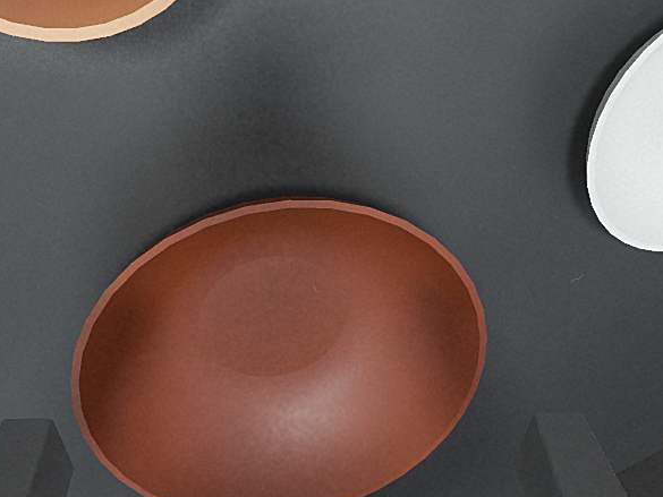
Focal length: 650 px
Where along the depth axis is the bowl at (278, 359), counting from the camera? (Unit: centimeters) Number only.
32.2
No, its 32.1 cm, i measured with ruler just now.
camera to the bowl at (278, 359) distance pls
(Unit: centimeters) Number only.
32.1
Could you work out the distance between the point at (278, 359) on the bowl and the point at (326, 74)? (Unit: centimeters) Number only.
14.1
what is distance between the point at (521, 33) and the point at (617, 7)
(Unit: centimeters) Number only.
4
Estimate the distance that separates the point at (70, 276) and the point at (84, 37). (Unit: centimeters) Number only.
14.6
